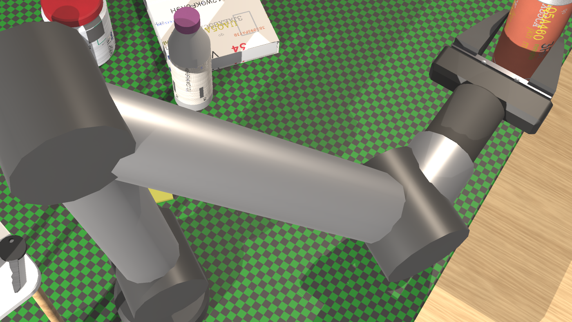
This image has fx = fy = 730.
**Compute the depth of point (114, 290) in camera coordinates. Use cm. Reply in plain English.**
80.8 cm or so.

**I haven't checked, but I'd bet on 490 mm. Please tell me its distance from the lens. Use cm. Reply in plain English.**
80.8 cm.

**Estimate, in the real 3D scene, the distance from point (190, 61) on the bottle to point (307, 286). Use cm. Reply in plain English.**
That's roughly 30 cm.

